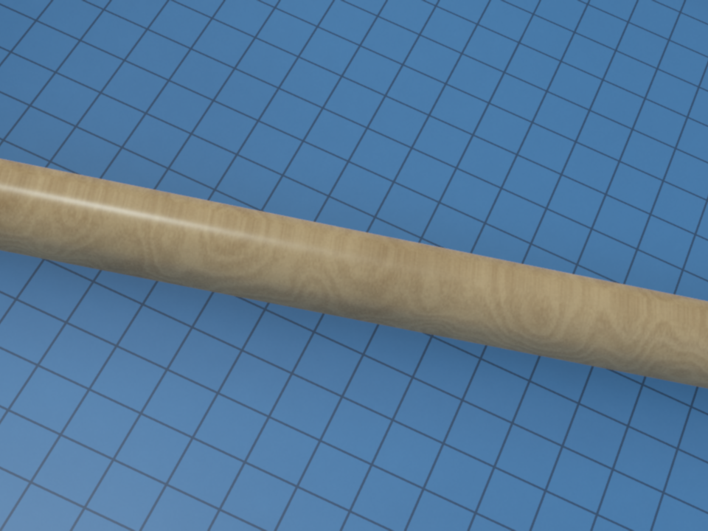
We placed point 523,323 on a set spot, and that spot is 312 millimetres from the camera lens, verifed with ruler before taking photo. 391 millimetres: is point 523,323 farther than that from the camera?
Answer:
Nope
